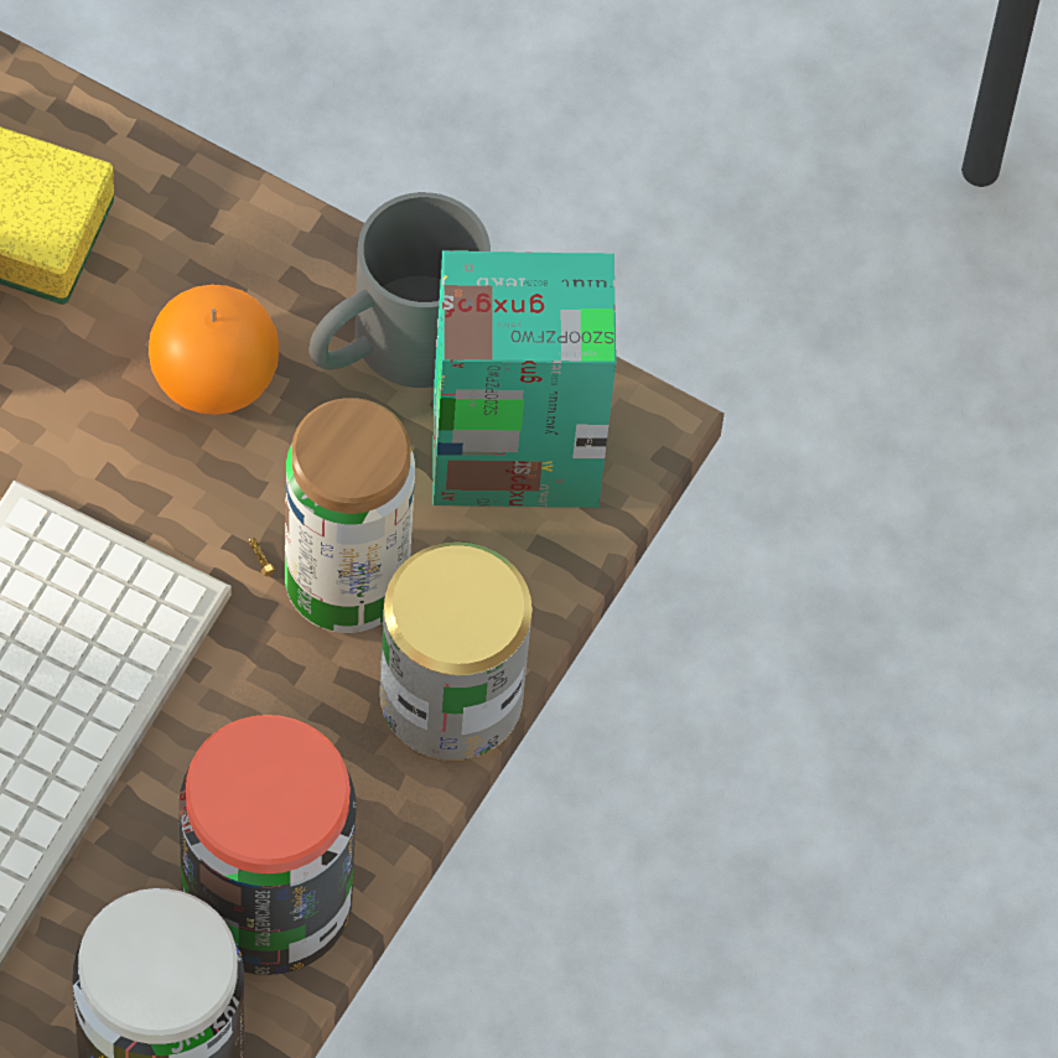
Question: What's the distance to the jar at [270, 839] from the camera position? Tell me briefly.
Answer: Estimated at 2.69 m.

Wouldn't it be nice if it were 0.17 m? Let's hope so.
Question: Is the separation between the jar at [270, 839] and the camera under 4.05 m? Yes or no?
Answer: yes

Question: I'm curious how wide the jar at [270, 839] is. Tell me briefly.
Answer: 0.08 m wide.

